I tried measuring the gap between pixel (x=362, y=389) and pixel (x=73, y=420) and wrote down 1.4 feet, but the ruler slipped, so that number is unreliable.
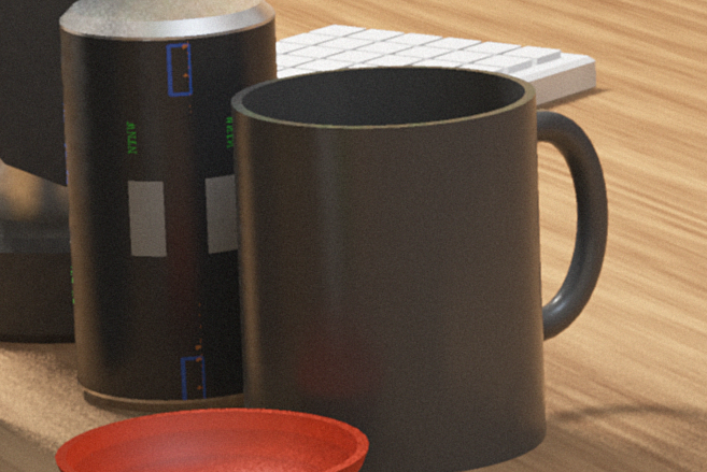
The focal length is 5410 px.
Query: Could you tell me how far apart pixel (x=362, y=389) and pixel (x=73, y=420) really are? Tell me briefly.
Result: That's roughly 0.4 feet.
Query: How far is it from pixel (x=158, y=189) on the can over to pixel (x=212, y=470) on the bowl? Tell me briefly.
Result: Estimated: 0.4 feet.
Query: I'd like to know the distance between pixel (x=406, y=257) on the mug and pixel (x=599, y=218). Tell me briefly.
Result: I get 0.3 feet.
